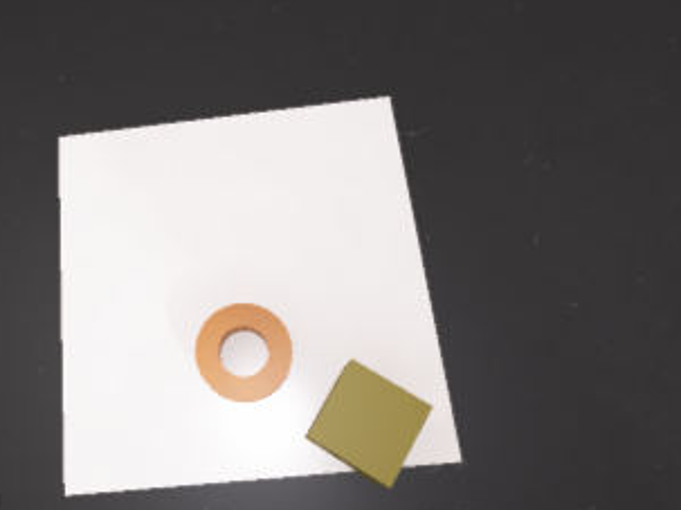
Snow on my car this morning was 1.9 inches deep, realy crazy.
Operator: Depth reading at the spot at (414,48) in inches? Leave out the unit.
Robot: 20.5
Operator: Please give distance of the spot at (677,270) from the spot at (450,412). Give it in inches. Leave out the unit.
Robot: 7
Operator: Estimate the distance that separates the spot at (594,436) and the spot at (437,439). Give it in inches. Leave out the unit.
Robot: 3.7
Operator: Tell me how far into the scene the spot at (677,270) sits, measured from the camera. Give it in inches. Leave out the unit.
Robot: 19.3
